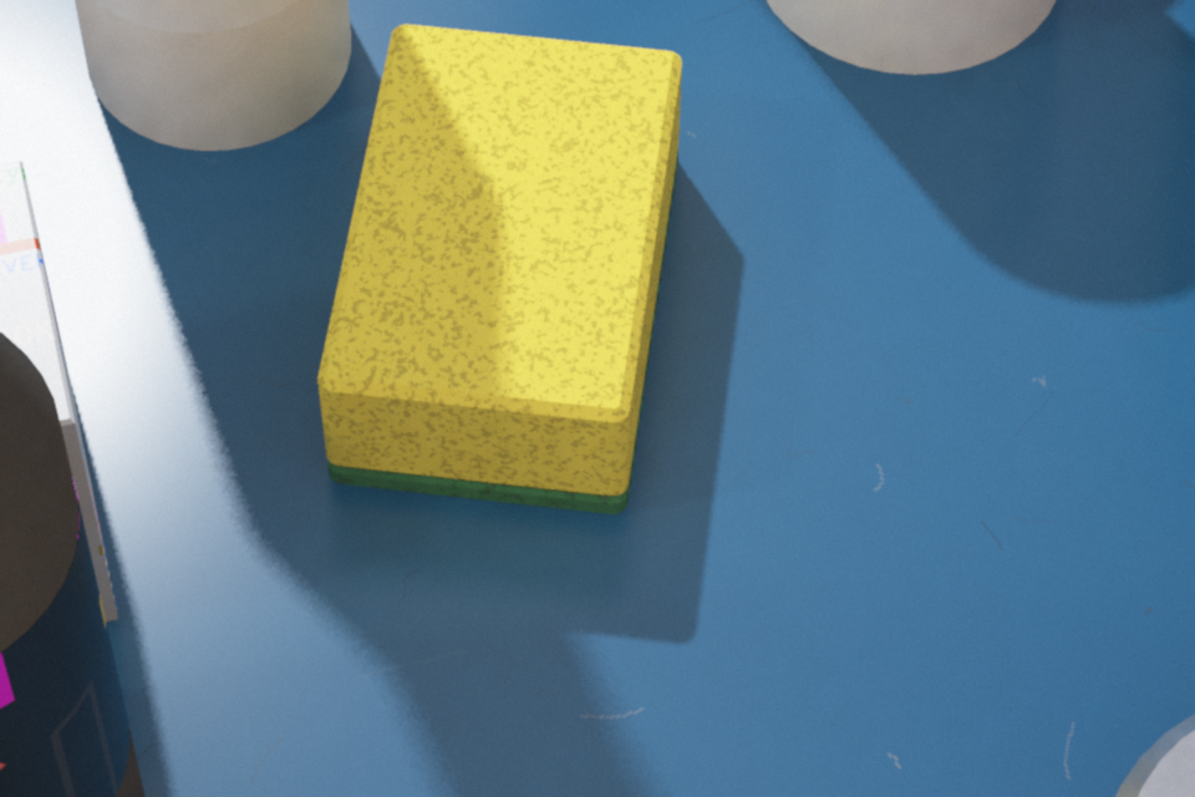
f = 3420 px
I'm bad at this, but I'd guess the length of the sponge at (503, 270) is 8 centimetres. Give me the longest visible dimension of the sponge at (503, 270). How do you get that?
Distance ≈ 71.4 cm
Opposite edges: (464, 497), (532, 37)
Size in the image = √((532 − 464)² + (497 − 37)²) = 465 px
True size = distance × size in the image ÷ focal length = 71.4 × 465 ÷ 3420 = 9.7 cm
